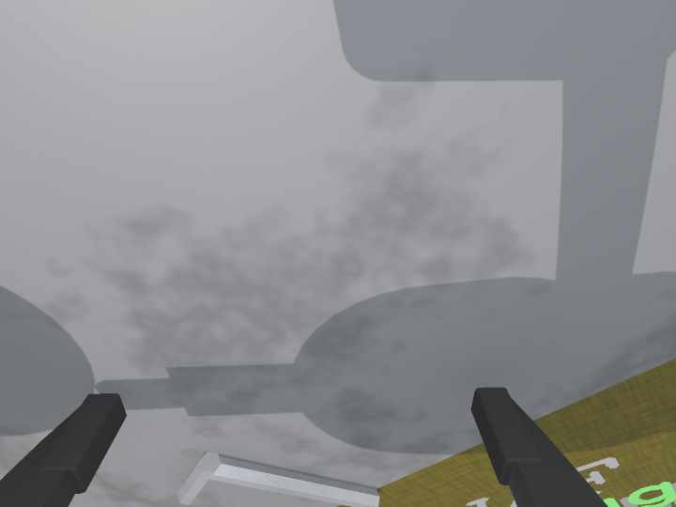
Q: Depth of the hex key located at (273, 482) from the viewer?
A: 14.7 centimetres
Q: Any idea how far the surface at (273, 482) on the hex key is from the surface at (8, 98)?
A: 13.8 centimetres
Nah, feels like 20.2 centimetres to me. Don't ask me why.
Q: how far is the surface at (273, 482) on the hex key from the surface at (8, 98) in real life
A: 13.8 centimetres
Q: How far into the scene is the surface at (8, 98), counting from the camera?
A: 7 centimetres
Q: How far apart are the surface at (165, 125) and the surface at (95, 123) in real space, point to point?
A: 1.2 centimetres
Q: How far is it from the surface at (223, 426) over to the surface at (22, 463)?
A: 5.3 centimetres
